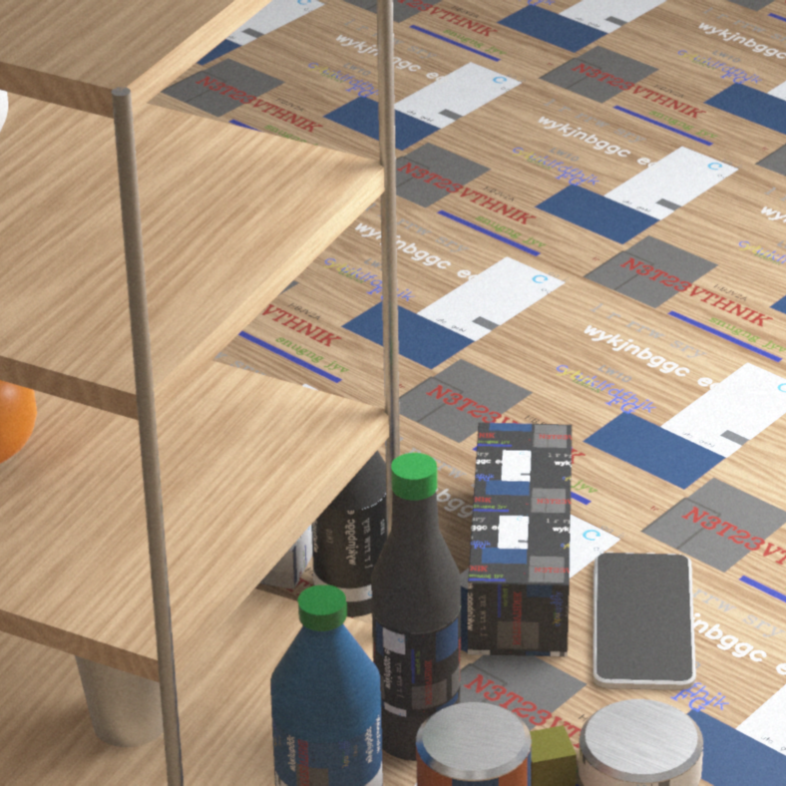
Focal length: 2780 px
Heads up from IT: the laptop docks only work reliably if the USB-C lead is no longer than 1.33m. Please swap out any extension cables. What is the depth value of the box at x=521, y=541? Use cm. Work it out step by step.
Real span ≈ 7.2 cm
Endpoints: (471, 538), (569, 540)
Span in the image = √((569 − 471)² + (540 − 538)²) = 98 px
Depth = focal length × real span ÷ span in the image = 2780 × 7.2 ÷ 98 = 204.2 cm
